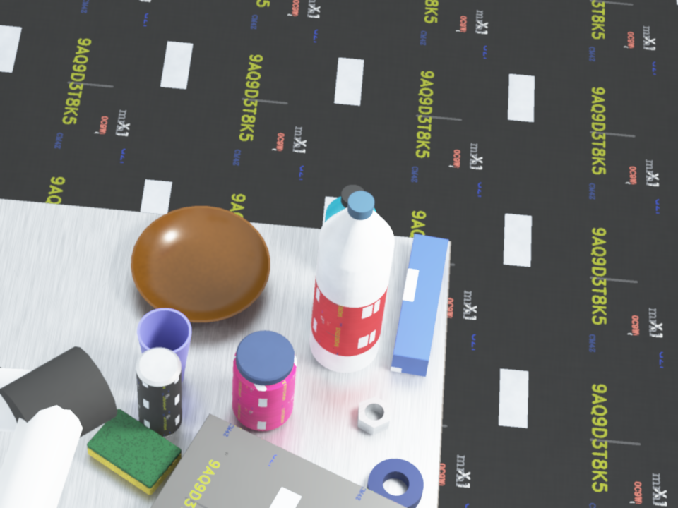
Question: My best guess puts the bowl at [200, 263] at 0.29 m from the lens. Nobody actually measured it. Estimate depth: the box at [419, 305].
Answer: Roughly 2.41 m.

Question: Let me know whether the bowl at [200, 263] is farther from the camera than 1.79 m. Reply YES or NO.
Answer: YES.

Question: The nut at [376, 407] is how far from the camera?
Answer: Roughly 2.36 m.

